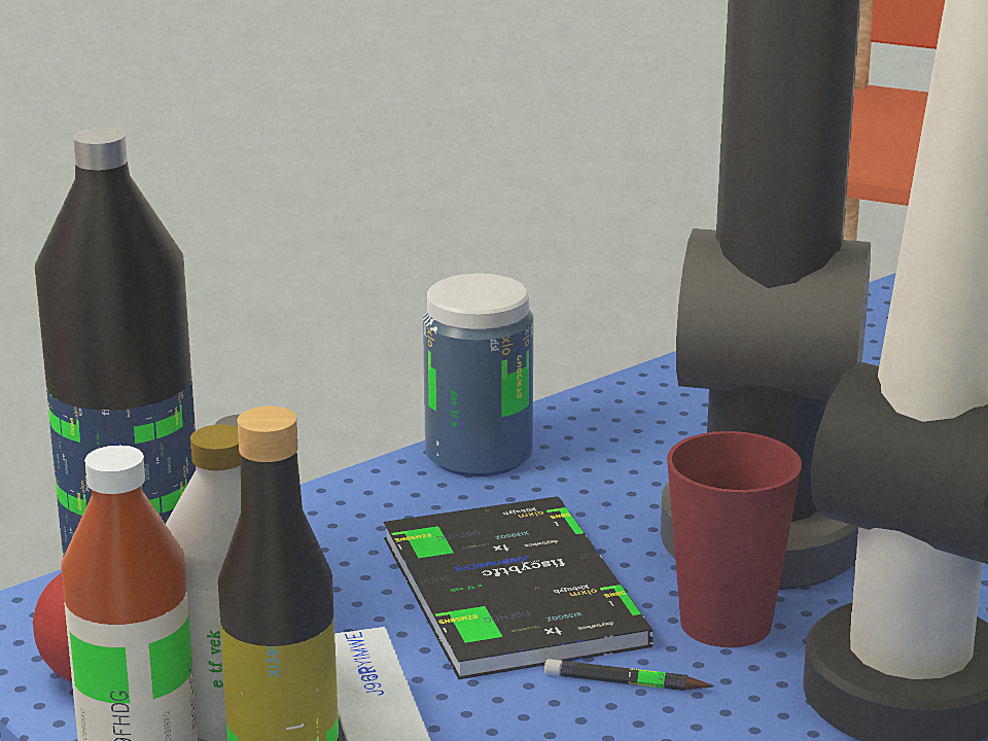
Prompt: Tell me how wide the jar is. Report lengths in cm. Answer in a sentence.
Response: I'd estimate 7.6 cm.

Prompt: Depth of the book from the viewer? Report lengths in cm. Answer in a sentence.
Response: I'd say 135.6 cm.

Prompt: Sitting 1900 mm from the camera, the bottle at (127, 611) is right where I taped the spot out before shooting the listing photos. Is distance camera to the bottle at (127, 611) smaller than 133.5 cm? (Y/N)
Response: N

